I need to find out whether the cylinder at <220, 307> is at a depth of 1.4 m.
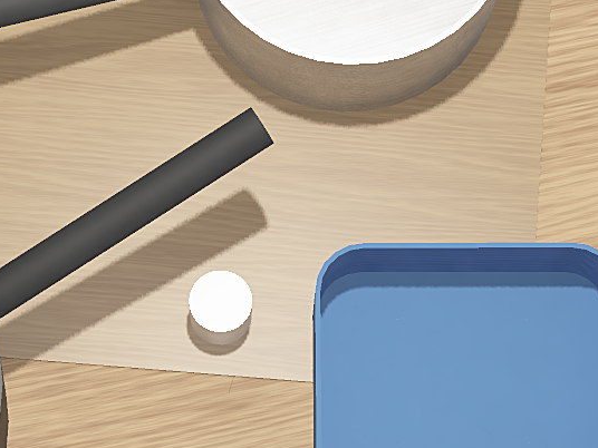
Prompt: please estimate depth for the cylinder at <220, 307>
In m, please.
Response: 1.87 m

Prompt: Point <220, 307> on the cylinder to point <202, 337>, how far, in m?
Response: 0.03 m

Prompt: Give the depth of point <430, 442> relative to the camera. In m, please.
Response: 1.89 m

